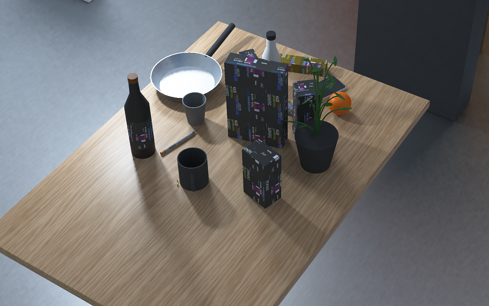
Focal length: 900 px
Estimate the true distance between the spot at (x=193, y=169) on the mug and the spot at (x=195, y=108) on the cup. Roughly 0.27 m.
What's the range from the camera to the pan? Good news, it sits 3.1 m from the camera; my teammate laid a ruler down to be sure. 3.1 m.
